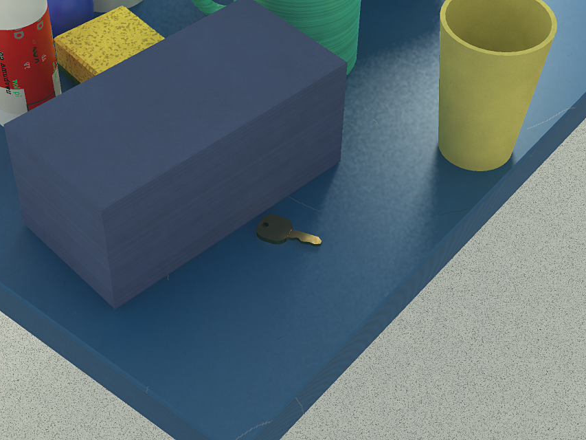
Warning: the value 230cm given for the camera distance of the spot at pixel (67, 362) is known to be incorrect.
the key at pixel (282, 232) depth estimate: 69.5cm.
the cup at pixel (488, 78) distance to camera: 67.5cm.
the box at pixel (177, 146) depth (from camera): 63cm.
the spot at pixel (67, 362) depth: 166.2cm.
